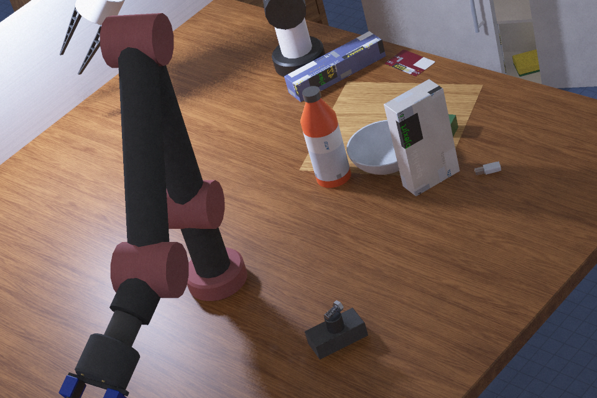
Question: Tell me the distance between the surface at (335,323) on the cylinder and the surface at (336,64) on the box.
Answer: 2.4 feet

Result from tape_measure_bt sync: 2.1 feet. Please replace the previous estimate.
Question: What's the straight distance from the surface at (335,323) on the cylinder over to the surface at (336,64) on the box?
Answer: 2.1 feet

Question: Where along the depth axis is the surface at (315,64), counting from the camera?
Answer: 8.2 feet

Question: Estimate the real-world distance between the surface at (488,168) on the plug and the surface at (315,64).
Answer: 1.4 feet

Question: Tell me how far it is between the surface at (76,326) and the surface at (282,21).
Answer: 2.1 feet

